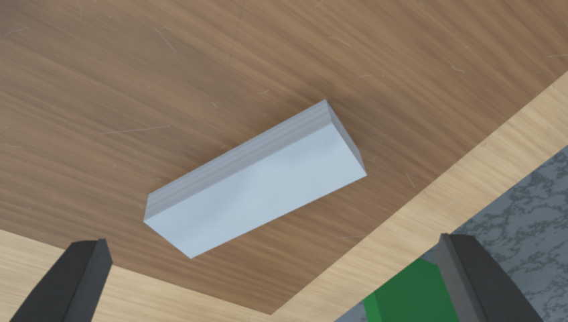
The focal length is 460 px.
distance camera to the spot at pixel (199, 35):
205 mm
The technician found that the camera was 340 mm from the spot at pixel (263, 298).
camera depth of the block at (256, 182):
234 mm
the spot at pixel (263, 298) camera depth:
340 mm
